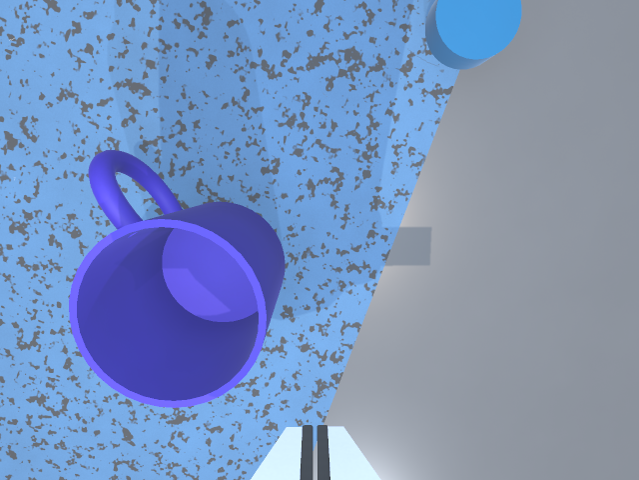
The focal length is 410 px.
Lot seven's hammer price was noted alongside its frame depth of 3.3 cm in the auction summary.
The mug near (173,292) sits 24.4 cm from the camera.
